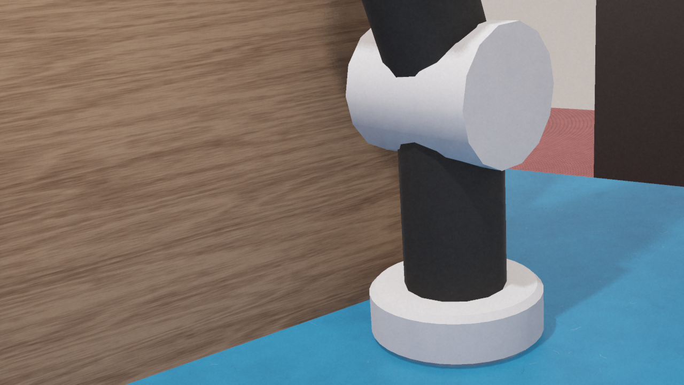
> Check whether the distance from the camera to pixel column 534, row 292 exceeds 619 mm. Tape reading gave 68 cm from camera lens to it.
Yes.
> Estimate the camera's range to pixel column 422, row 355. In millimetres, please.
662 mm.
